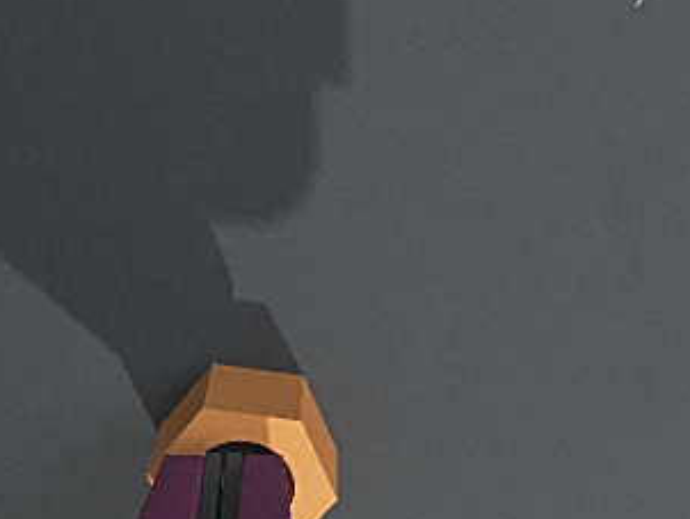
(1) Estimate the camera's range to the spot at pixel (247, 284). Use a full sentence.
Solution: The z-distance from the camera to the spot at pixel (247, 284) is 5.9in.
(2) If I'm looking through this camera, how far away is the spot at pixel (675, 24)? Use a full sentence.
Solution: The range from the camera to the spot at pixel (675, 24) is 5.3in.
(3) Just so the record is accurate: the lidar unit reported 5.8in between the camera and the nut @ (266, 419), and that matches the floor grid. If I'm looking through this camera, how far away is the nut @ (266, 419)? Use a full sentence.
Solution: The distance from the camera to the nut @ (266, 419) is 5.8in.
